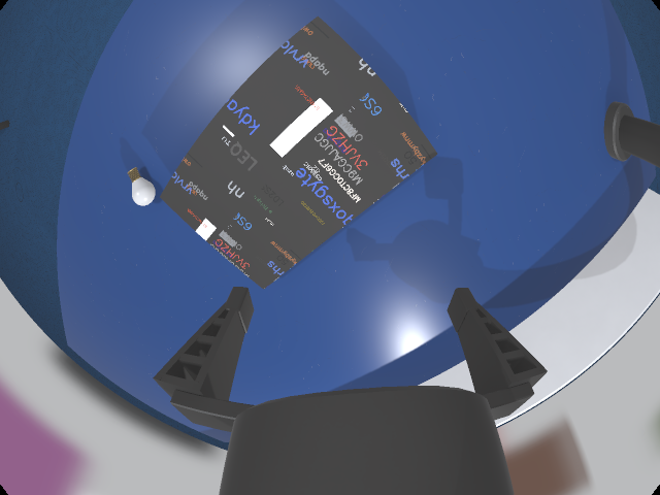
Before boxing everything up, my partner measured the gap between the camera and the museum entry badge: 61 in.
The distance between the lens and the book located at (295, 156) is 7.7 in.
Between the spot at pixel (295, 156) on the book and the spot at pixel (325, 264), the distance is 5.4 in.
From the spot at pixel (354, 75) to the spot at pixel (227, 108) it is 4.1 in.
